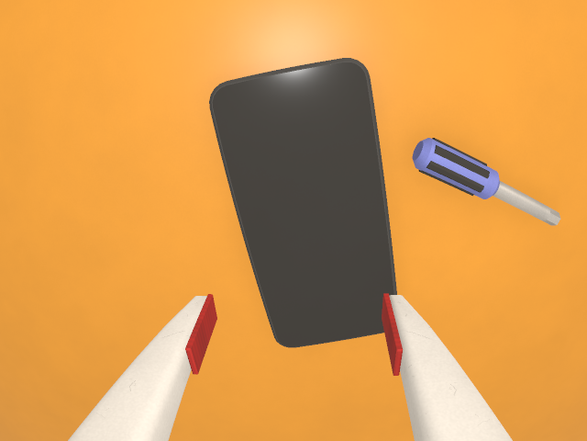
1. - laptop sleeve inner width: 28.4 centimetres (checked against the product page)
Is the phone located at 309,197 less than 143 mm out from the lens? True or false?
false
